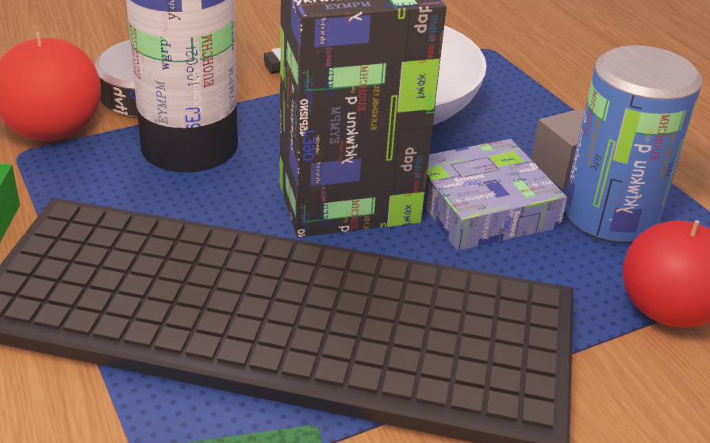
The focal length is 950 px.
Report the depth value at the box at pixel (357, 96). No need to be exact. 59 cm
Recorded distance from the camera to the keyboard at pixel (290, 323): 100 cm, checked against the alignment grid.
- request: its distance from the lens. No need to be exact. 100 cm
